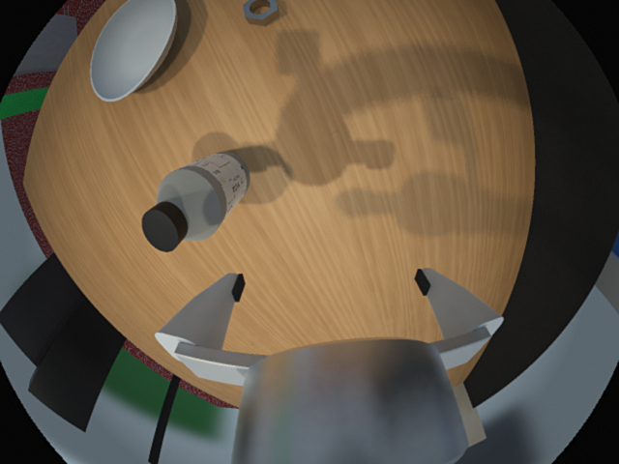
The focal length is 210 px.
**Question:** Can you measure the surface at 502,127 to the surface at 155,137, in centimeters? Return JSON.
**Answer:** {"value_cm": 45}

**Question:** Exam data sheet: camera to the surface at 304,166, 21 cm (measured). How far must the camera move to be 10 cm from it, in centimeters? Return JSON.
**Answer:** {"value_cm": 11}

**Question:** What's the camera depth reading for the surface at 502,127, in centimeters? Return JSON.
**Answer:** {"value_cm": 17.2}

